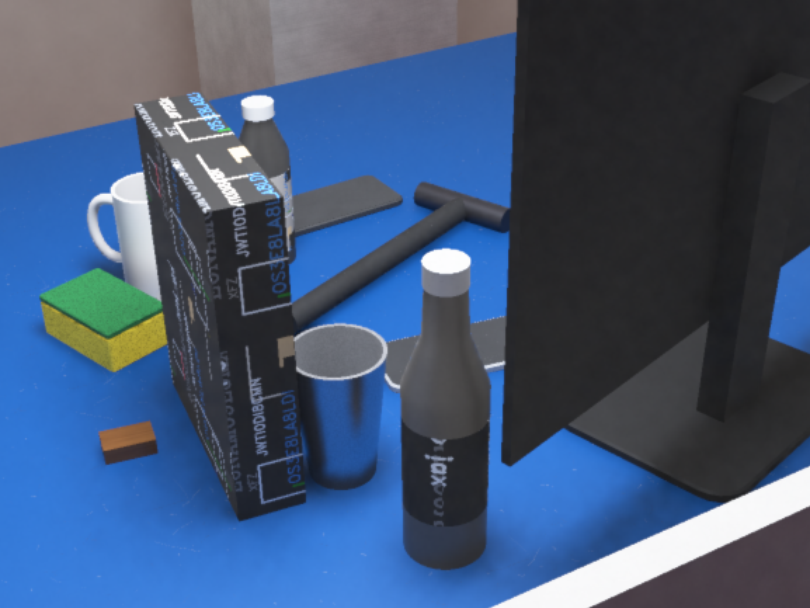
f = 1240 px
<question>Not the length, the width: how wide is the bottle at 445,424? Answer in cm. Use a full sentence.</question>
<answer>The span of the bottle at 445,424 from edge to edge is 5.8 cm.</answer>
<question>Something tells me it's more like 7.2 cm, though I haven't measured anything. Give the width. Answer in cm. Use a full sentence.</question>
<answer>The bottle at 445,424 measures 5.8 cm across.</answer>
